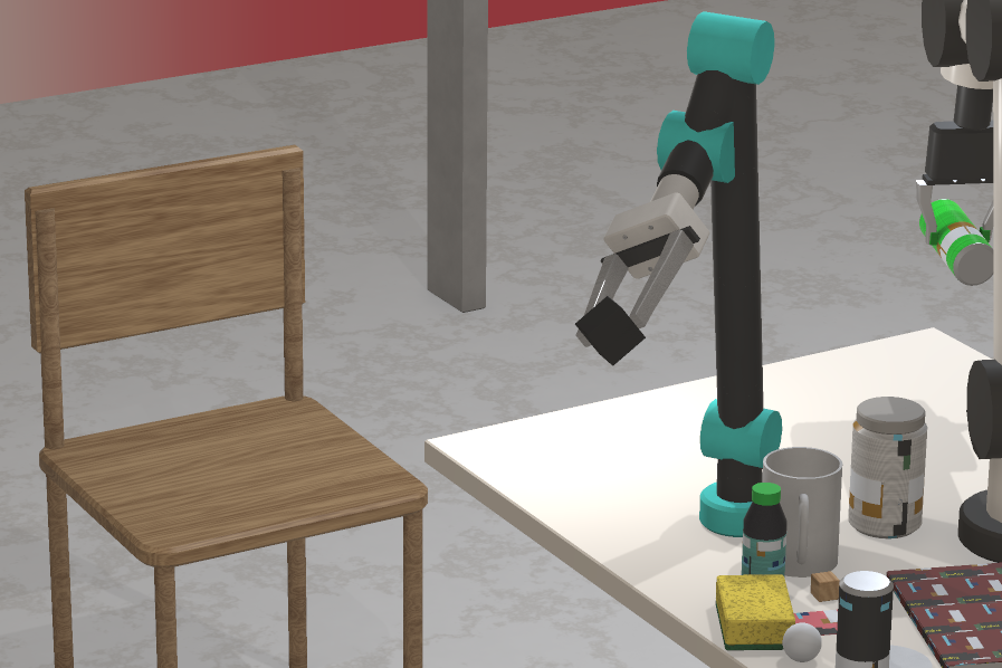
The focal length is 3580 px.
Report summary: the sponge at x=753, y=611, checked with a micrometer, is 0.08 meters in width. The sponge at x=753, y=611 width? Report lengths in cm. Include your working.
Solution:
Real span ≈ 8.0 cm (given)
So the width is 8.0 cm.
